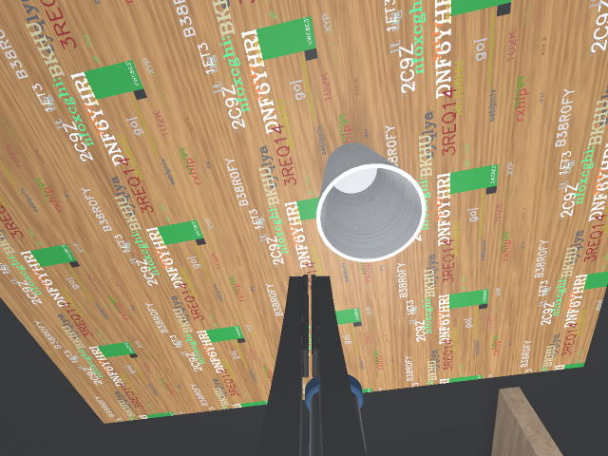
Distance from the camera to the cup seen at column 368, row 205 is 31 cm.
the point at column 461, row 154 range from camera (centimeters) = 32
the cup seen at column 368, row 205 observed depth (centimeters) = 31
